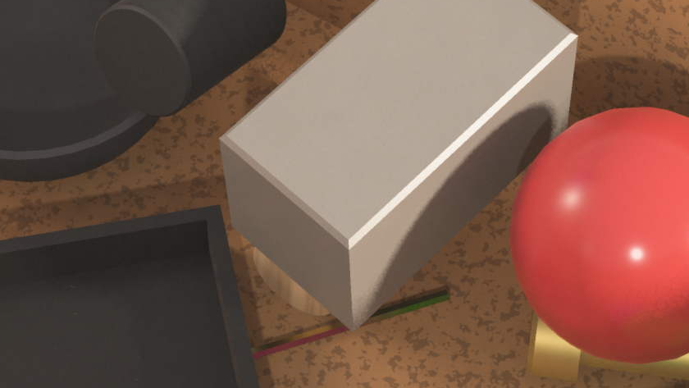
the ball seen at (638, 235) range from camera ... 0.556 m
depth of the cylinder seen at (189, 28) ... 0.621 m
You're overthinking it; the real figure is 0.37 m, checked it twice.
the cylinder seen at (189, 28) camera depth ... 0.37 m
